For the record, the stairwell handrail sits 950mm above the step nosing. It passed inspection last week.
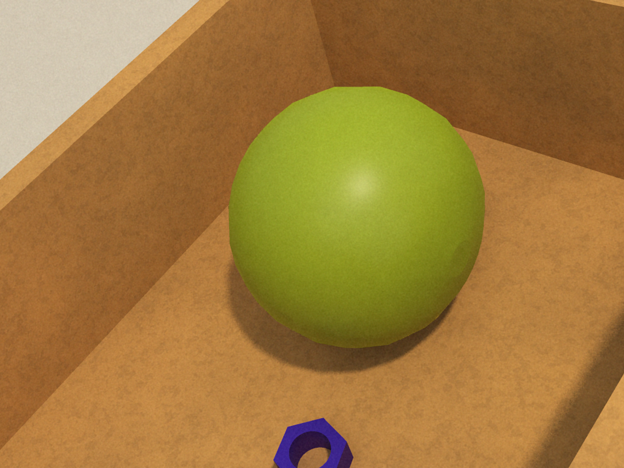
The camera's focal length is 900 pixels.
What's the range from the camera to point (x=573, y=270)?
292mm
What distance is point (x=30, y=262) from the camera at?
282mm
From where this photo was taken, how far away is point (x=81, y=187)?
288mm
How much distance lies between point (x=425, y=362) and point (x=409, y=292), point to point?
45mm
